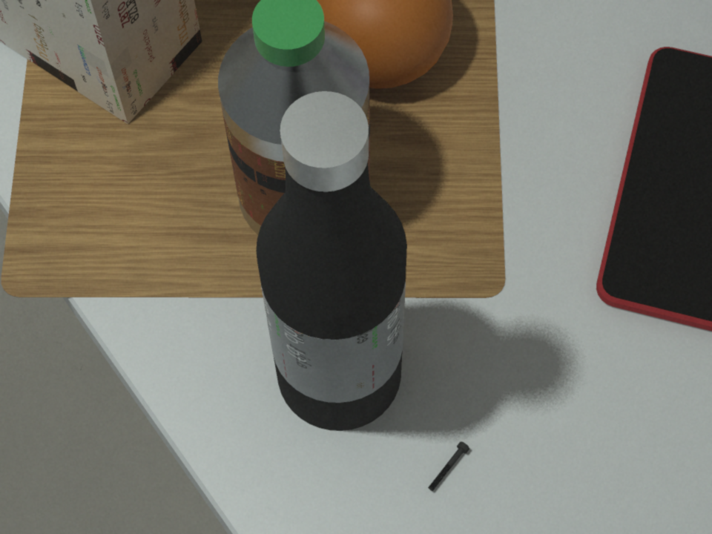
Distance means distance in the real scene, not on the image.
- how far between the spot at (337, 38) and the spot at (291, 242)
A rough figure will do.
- 13 cm
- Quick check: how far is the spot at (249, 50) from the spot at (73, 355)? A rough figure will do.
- 84 cm
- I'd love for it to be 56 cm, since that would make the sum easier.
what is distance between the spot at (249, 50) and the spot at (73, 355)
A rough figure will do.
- 84 cm
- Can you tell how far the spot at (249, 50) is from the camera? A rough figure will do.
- 63 cm
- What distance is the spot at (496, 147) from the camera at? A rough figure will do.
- 76 cm
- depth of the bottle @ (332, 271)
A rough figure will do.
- 55 cm
